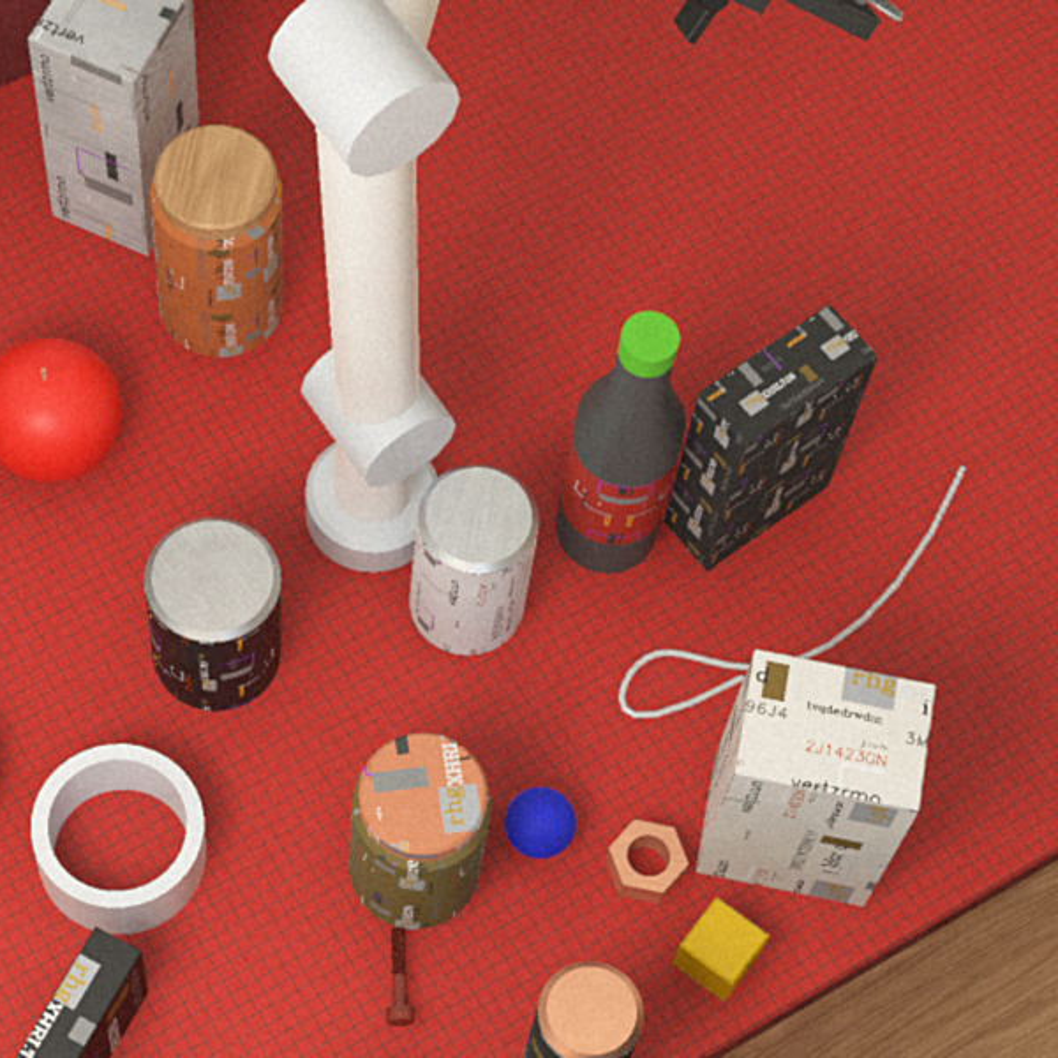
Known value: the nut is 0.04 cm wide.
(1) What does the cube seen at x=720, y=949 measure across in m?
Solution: My estimate is 0.04 m.
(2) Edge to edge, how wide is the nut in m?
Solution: Roughly 0.04 m. The 0.04 cm figure must have the wrong number or unit.
